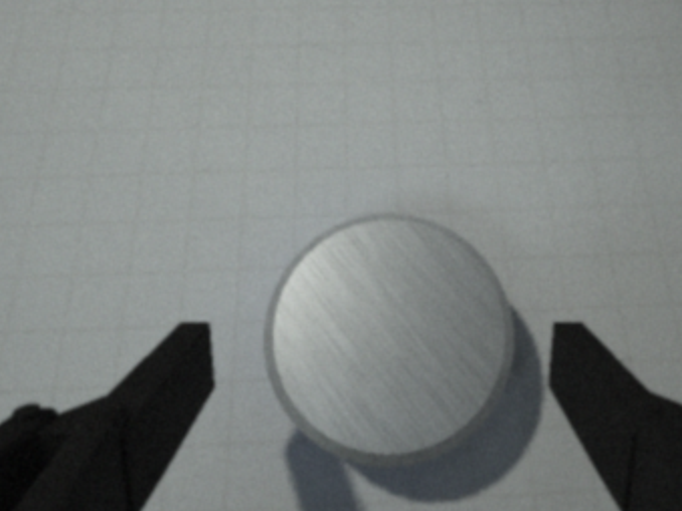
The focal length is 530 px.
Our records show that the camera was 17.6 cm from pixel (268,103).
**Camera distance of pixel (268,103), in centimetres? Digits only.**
17.6

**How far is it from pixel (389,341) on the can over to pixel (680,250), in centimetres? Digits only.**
9.8

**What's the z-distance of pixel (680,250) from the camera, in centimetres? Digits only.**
15

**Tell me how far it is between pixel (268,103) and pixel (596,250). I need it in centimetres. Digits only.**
11.5

